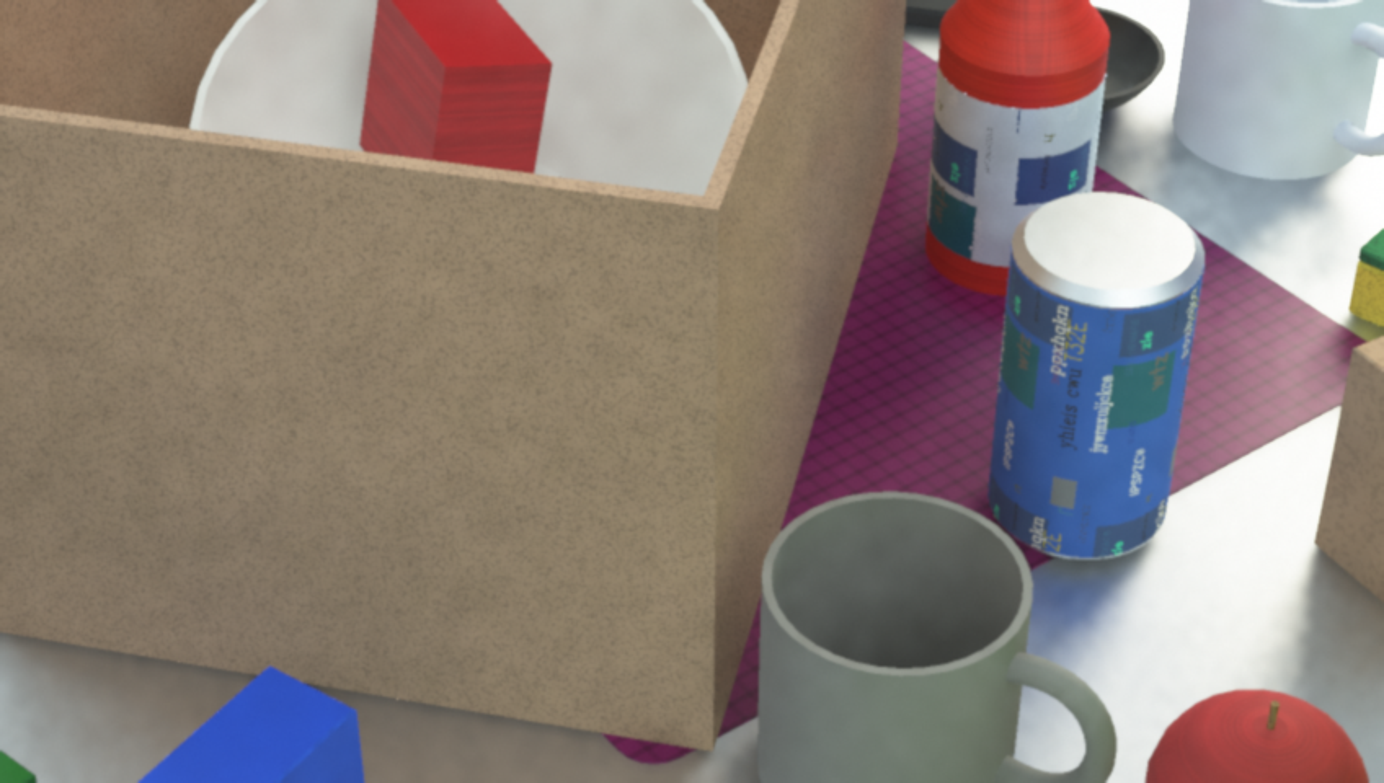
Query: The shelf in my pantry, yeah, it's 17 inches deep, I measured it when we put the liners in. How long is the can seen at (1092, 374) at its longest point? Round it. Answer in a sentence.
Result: The overall length of the can seen at (1092, 374) works out to 5 inches.
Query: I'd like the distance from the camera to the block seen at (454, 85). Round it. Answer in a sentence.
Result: The distance from the camera to the block seen at (454, 85) is 35 inches.
